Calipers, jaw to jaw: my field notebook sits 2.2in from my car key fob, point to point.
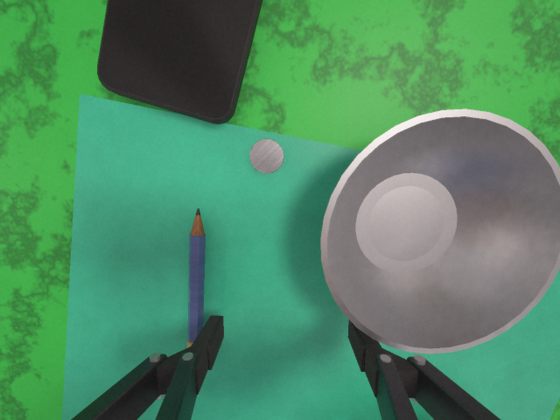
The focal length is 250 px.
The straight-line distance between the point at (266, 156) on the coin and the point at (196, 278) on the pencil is 3.3in.
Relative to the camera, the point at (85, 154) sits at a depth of 5.7in.
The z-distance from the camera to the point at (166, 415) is 3.4in.
